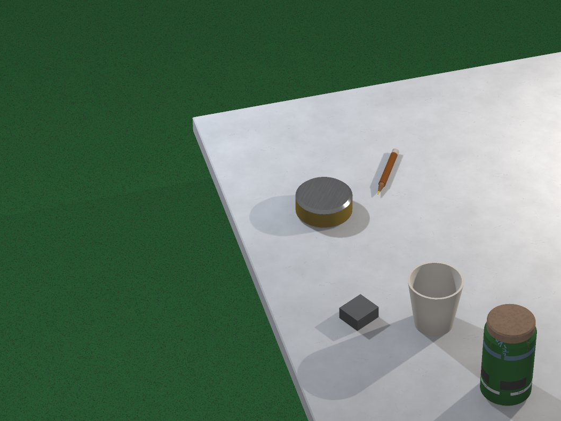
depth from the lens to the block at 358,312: 2.85 metres
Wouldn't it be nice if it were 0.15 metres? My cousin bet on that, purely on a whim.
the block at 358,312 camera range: 2.85 metres
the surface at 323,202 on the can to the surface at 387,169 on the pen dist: 0.15 metres
